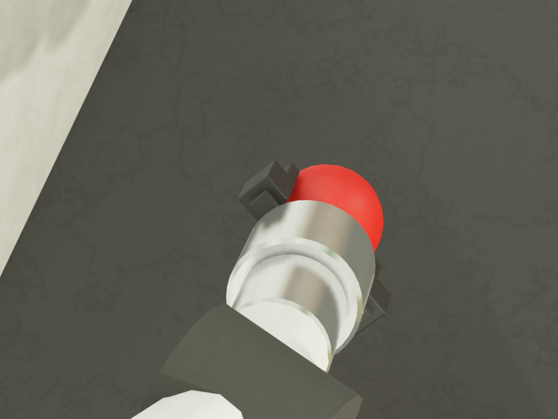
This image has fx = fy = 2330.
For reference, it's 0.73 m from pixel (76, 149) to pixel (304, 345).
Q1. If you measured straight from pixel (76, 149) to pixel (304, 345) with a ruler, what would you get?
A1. 0.73 m

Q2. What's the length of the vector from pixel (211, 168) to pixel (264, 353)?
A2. 0.749 m

